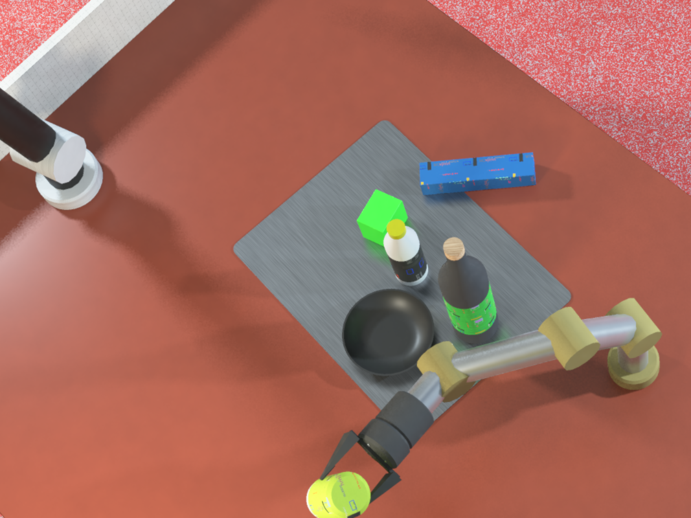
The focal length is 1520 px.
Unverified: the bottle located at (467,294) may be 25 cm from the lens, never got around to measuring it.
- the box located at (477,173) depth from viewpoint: 258 cm
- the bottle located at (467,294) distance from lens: 232 cm
